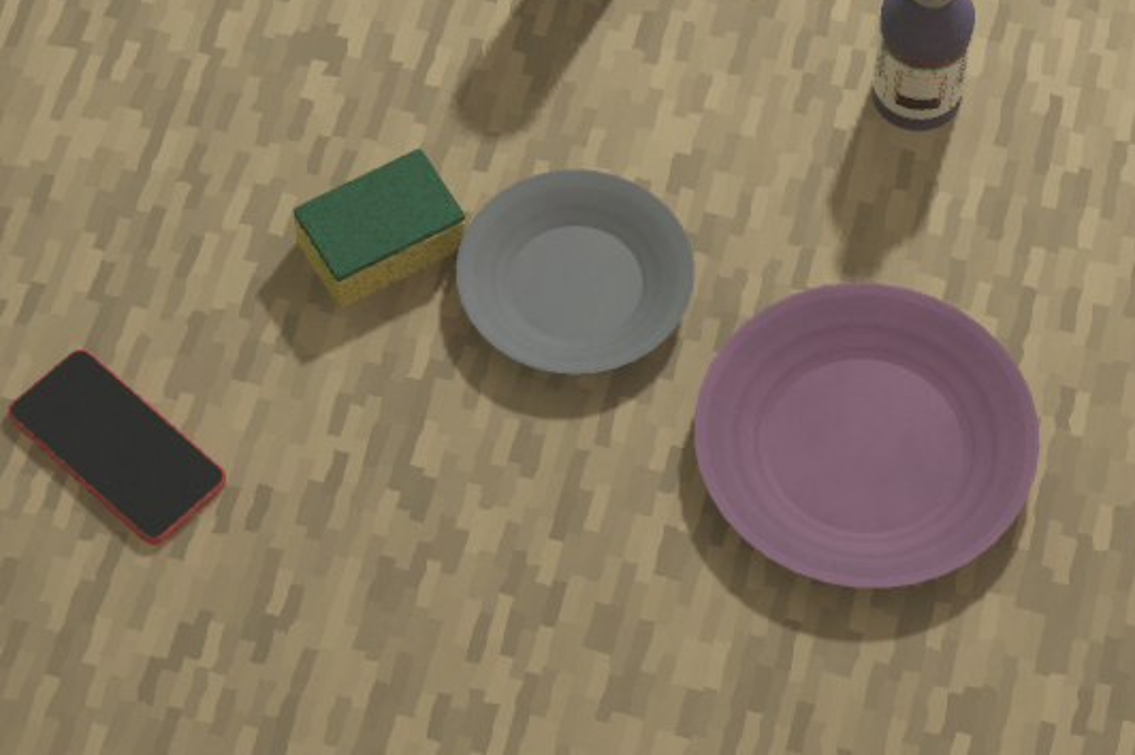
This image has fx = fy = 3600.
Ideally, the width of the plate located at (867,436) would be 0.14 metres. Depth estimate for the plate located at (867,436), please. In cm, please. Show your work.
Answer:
Real span ≈ 22.0 cm
Edge pixels: (694, 436), (1037, 436)
Span in pixels = 1037 - 694 = 343 px
Distance from the camera = focal length * real span / span in pixels = 3600 * 22.0 / 343 = 230.9 cm
